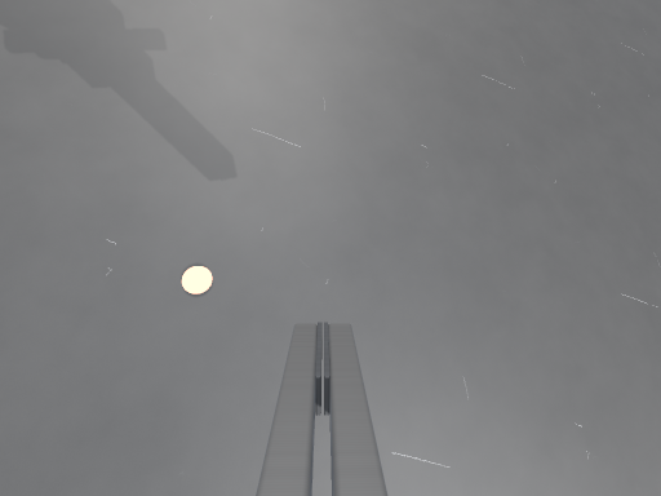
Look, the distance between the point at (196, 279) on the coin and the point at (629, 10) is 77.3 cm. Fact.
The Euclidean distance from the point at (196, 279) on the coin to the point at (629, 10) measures 77.3 cm.
